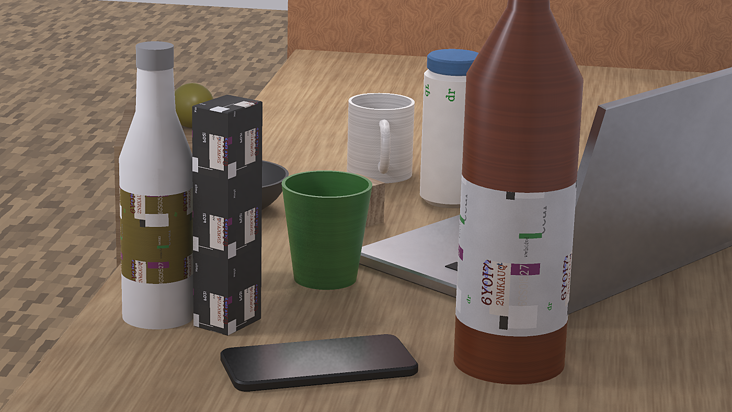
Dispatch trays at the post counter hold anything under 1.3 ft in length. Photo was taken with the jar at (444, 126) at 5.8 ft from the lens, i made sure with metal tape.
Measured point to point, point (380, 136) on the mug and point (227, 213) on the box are 1.4 ft apart.
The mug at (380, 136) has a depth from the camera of 6 ft.
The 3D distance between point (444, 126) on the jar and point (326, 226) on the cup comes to 0.9 ft.
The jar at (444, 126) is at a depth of 5.8 ft.
